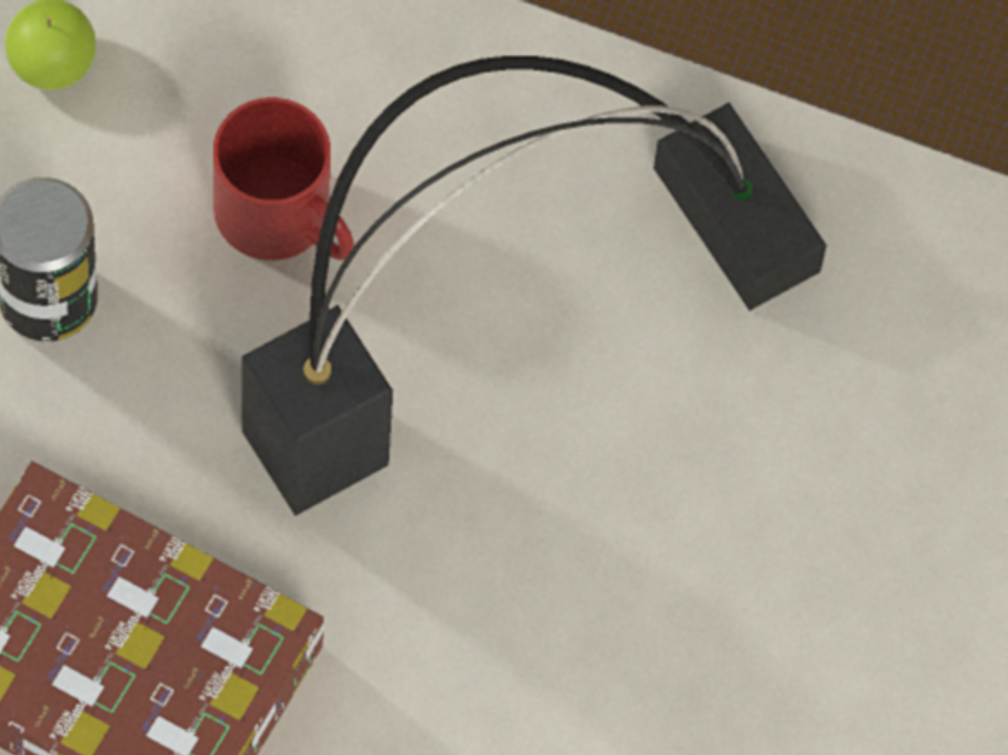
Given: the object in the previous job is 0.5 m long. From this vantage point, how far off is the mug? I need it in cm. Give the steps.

Physical span ≈ 7.5 cm
Edges: (213, 179), (329, 179)
Span in the image = 329 - 213 = 116 px
Focal length ≈ 5750 px
Distance = focal length · physical span / span in the image = 5750 · 7.5 / 116 = 371.8 cm
